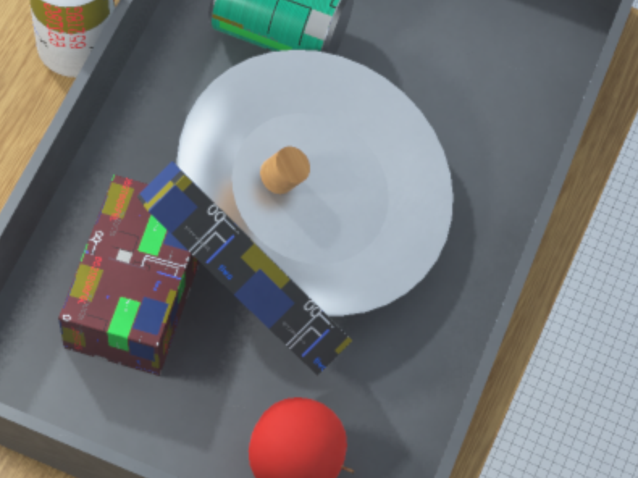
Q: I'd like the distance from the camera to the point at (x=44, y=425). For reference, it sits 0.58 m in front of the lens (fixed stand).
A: Depth: 0.58 m.
